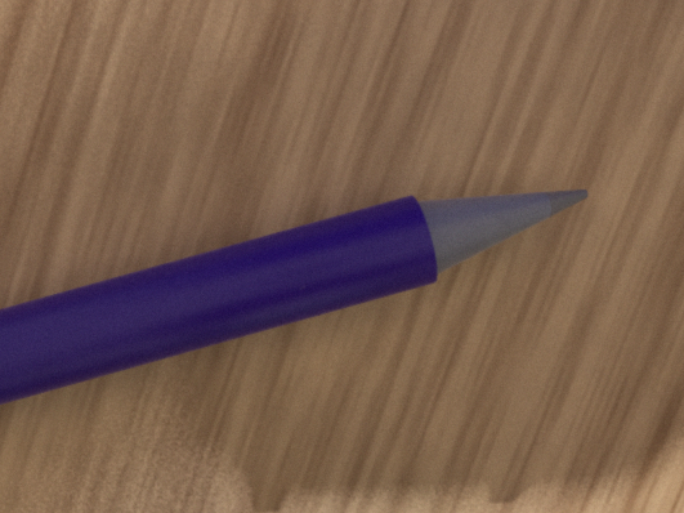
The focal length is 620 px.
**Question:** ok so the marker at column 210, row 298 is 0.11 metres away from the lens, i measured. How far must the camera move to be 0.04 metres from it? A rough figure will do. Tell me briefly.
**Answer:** That would be 0.07 metres.

